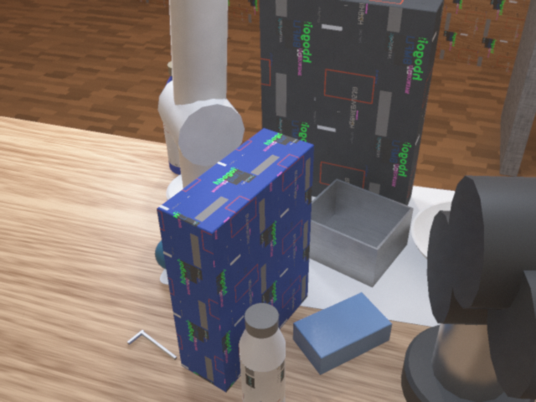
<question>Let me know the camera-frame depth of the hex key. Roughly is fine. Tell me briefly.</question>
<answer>Roughly 66 centimetres.</answer>
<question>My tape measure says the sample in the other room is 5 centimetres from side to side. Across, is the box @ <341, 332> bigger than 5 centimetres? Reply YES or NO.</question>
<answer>YES</answer>
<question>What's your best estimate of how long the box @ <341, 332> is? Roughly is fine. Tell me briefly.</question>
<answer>Roughly 10 centimetres at its longest.</answer>
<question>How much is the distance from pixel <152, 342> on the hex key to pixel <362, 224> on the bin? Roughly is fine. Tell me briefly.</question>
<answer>32 centimetres or so.</answer>
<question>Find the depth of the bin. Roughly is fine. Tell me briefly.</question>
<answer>Close to 81 centimetres.</answer>
